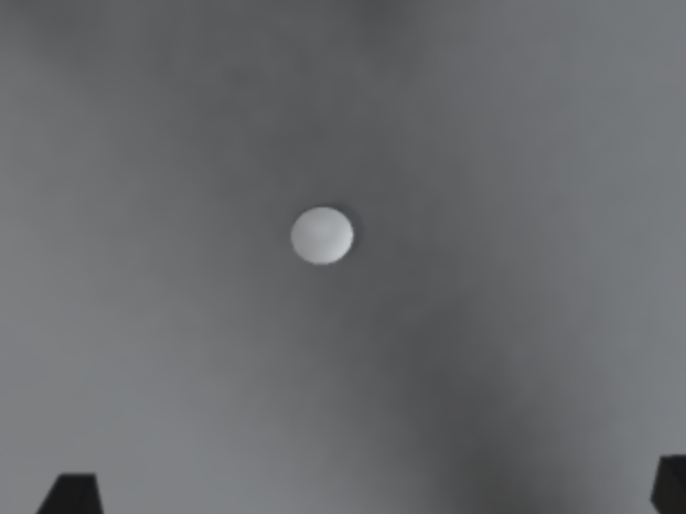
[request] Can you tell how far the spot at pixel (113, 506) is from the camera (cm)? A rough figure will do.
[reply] 27 cm
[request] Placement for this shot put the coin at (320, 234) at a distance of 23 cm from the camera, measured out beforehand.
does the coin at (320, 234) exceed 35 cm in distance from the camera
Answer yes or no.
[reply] no
